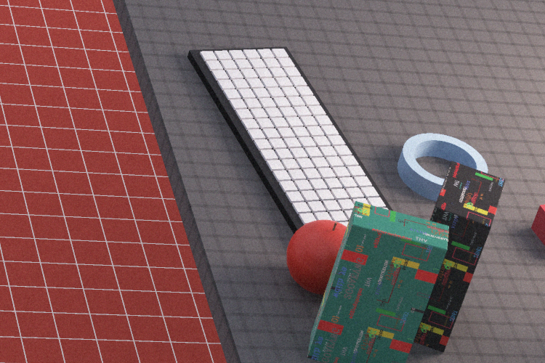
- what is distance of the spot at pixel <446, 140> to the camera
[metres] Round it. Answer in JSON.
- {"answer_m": 3}
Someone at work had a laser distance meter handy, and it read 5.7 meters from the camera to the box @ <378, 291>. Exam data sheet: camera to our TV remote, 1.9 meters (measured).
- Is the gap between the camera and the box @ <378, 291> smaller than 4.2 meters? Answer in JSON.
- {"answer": false}
